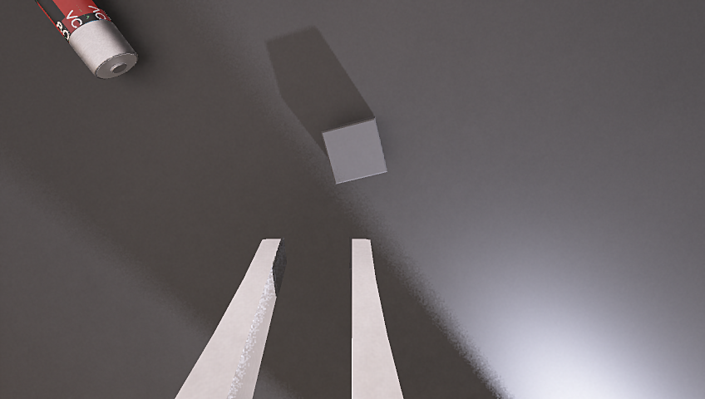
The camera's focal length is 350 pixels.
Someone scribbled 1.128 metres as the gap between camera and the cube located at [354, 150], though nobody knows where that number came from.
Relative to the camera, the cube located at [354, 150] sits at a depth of 0.155 metres.
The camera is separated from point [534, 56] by 0.163 metres.
